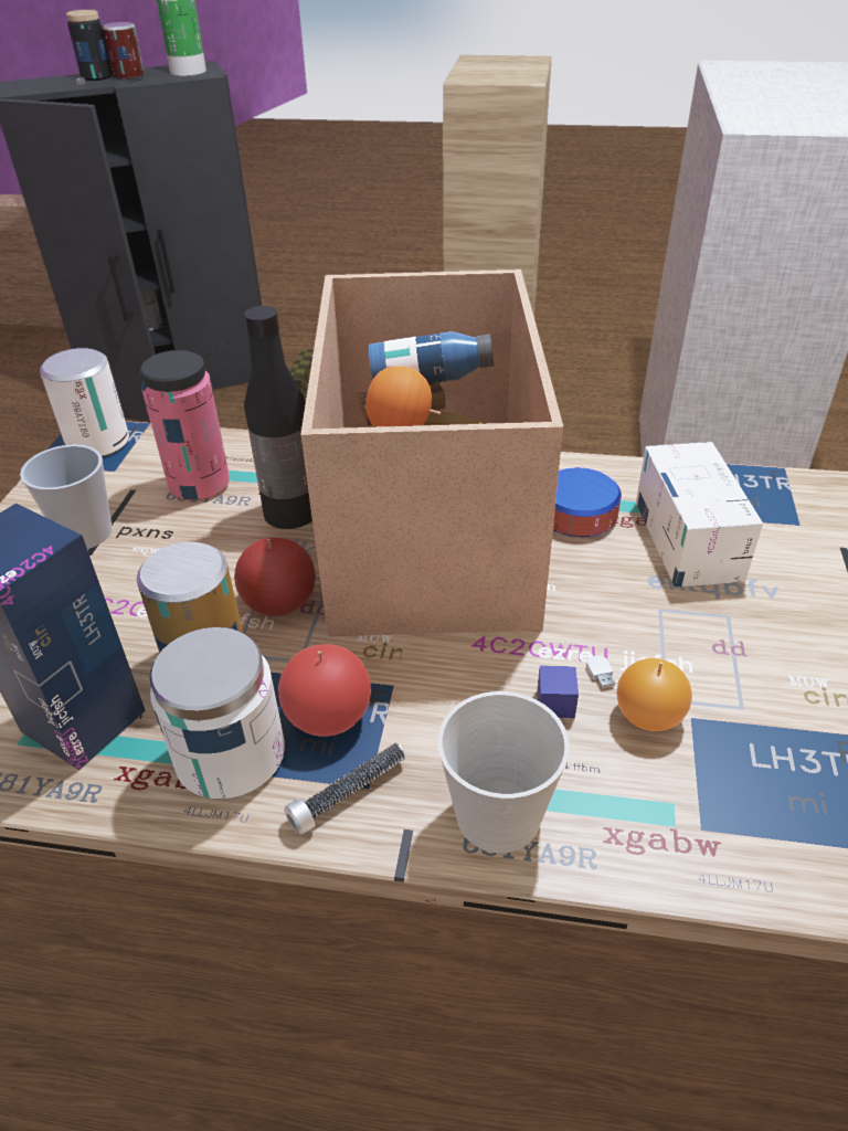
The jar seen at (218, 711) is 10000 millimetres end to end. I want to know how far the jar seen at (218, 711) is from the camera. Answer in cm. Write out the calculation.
10000 millimetres can't be right, so I'll go by the picture.
True span: about 13.0 cm
Endpoints: (197, 631), (238, 795)
Apparent span = sqrt((238 - 197)^2 + (795 - 631)^2) = 169 px
Focal length: about 860 px
Depth = focal length * true span / apparent span = 860 * 13.0 / 169 = 66.2 cm
